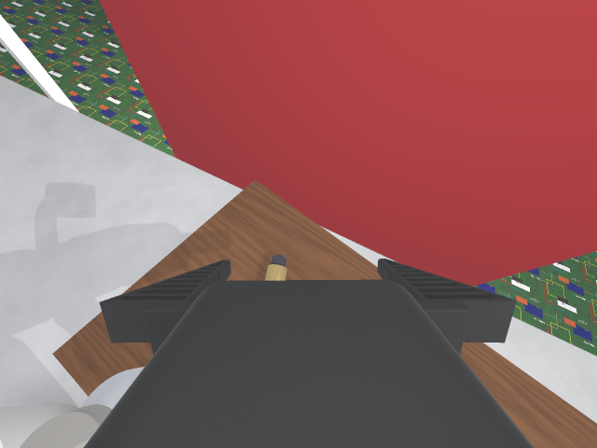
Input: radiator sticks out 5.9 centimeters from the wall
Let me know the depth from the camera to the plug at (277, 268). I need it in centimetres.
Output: 25.6
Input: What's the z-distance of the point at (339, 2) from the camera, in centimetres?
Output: 38.7
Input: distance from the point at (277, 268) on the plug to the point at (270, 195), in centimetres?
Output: 11.7
